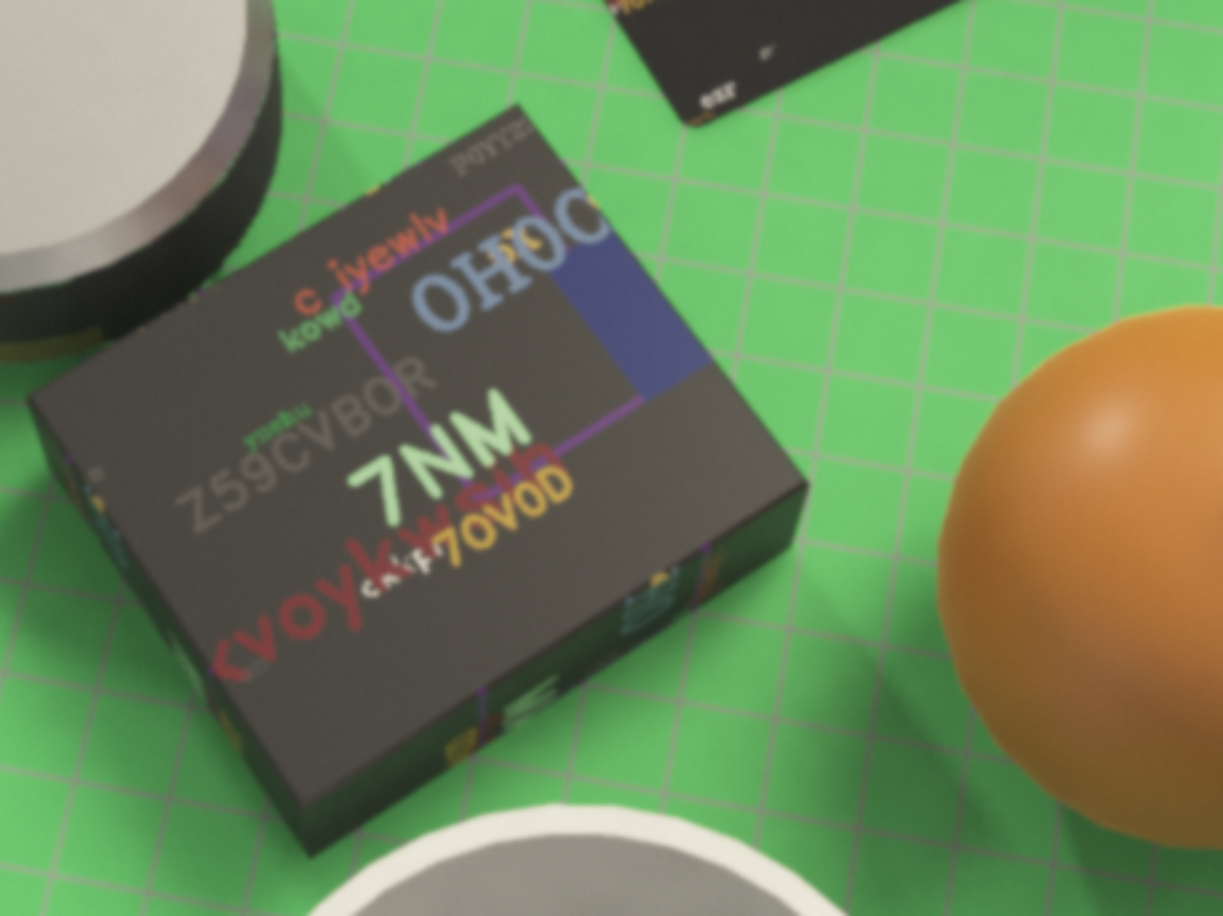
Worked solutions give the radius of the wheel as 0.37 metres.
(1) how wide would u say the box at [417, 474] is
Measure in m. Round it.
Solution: 0.09
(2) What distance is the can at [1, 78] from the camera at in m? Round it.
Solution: 0.45
